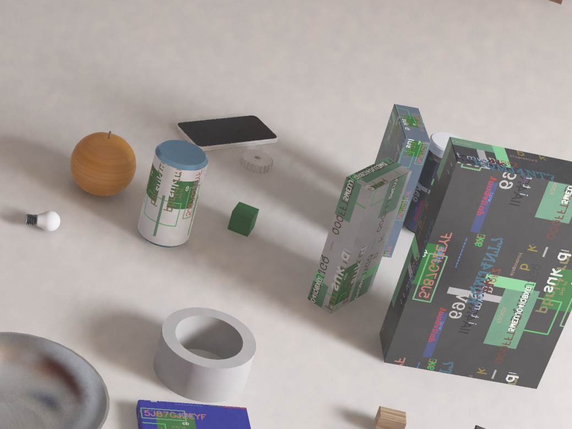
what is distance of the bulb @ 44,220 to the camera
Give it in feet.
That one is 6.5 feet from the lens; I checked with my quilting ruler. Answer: 6.5
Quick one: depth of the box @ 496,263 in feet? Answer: 6.1
